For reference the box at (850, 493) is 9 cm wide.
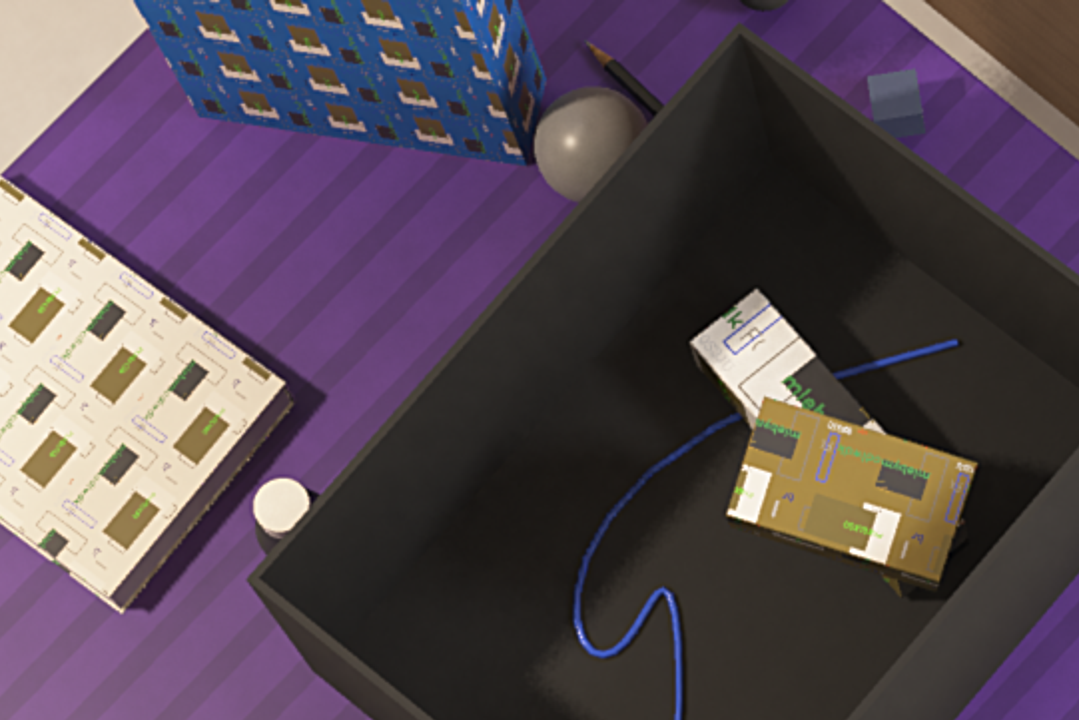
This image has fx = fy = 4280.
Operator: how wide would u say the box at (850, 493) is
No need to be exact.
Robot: 9 cm
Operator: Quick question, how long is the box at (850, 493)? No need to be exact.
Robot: 15 cm
